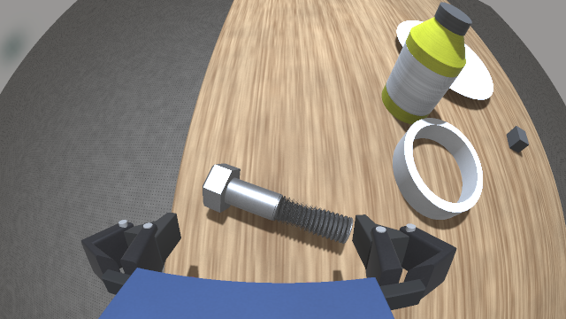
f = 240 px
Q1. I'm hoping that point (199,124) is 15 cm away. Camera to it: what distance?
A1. 21 cm

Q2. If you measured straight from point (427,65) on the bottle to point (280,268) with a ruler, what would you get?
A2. 19.3 cm

